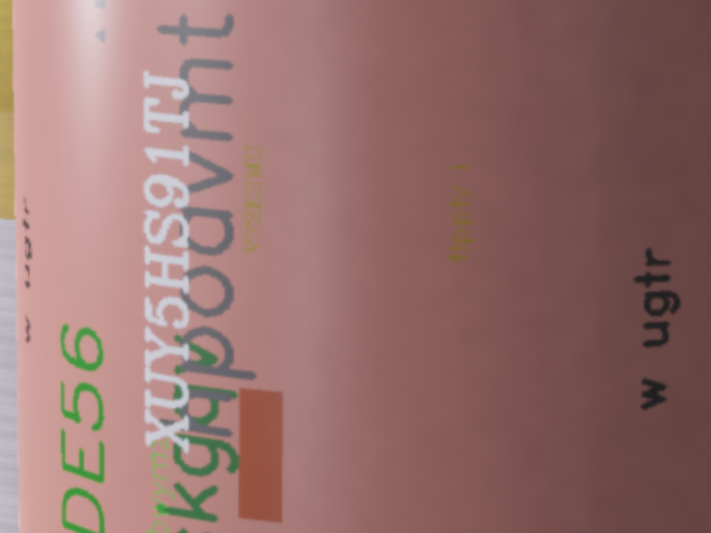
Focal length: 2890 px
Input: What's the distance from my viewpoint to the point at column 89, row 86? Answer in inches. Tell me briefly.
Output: Close to 9.8in.
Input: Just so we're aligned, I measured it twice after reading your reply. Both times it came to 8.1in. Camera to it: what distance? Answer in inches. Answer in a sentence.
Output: The depth is 8.1in.
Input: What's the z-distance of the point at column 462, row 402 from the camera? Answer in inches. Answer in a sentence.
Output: The depth is 7.7in.
